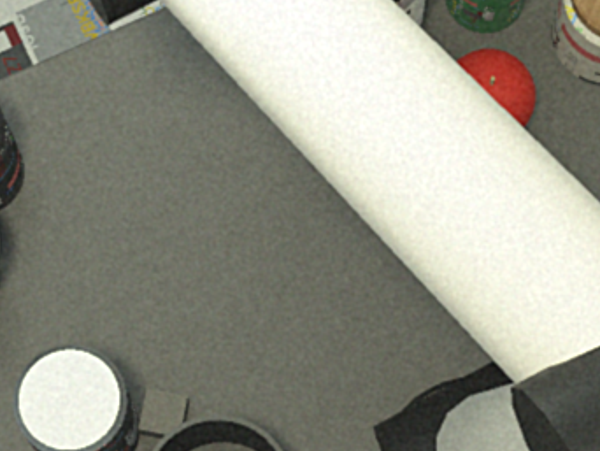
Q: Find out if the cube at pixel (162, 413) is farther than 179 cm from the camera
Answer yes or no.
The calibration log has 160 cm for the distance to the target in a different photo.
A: No
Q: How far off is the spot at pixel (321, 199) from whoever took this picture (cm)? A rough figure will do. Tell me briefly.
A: Somewhere near 153 cm.
